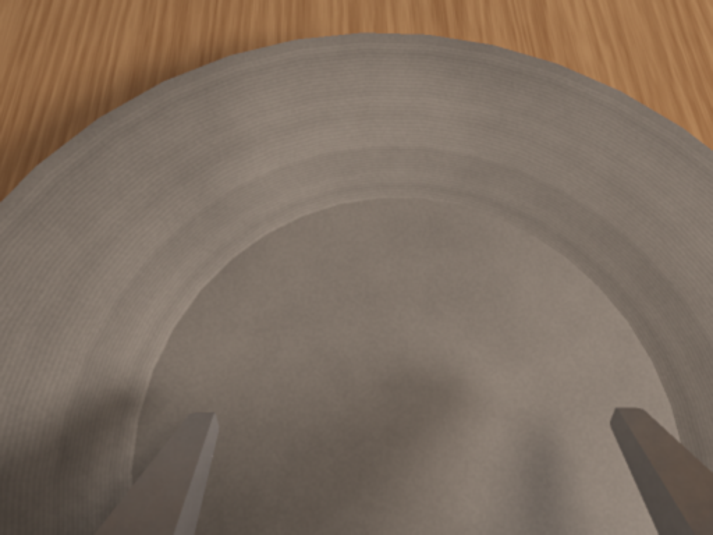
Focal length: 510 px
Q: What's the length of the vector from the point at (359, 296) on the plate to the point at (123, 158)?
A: I get 0.068 metres.
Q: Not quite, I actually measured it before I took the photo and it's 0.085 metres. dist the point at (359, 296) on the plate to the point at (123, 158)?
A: According to the information above, 0.085 metres.
